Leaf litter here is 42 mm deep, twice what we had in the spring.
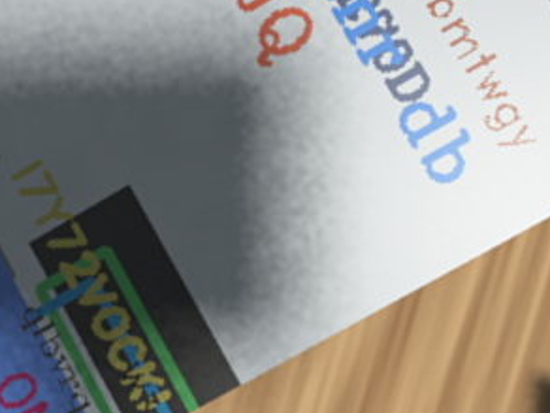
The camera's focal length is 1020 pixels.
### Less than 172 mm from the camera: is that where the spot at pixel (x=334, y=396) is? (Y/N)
Y

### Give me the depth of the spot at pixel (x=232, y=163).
I'd estimate 123 mm.

